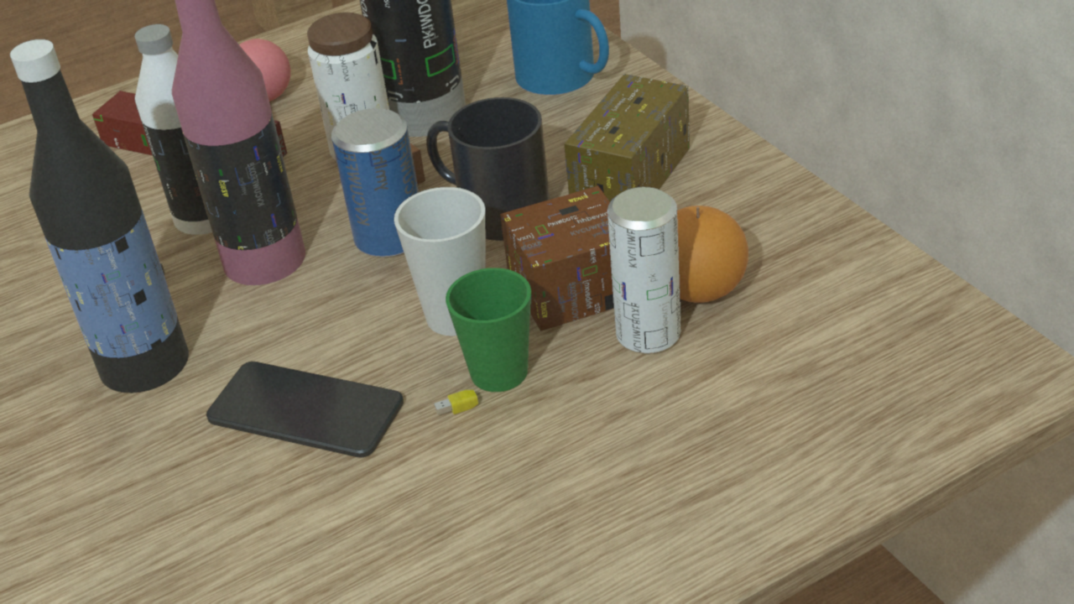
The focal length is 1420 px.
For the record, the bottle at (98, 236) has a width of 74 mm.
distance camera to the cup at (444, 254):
1127 mm
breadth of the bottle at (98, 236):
74 mm
